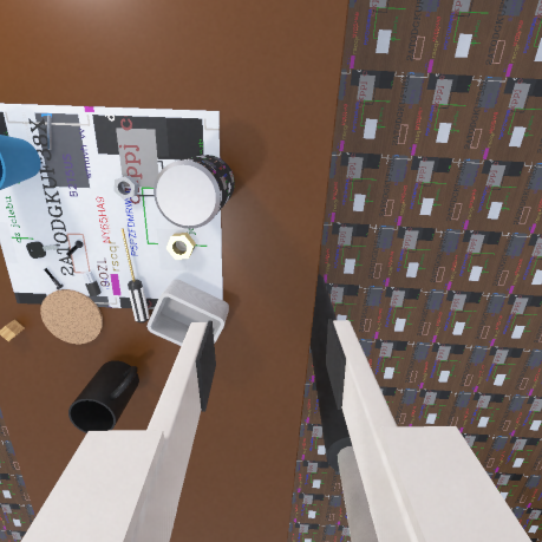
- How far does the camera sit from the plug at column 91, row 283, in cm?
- about 49.5 centimetres
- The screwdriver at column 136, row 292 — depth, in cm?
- about 48.8 centimetres
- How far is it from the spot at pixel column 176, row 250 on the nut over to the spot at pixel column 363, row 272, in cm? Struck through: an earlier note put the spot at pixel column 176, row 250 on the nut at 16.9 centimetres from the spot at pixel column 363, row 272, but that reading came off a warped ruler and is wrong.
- about 95.1 centimetres
